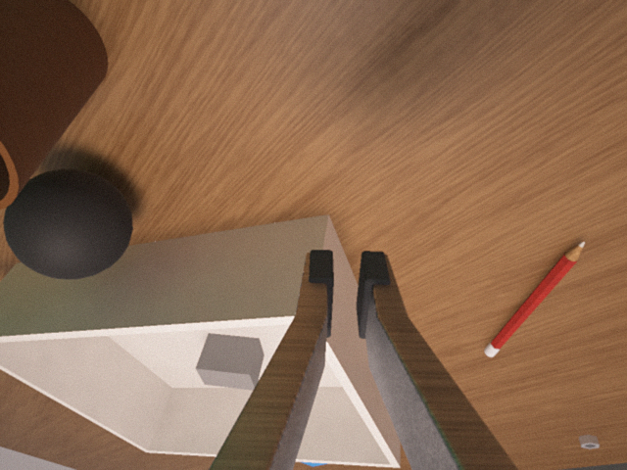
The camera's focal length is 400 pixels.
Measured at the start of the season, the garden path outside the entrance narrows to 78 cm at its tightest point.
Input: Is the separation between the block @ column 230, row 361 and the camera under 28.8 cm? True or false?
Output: False
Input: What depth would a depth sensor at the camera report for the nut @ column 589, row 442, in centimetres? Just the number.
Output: 42.2
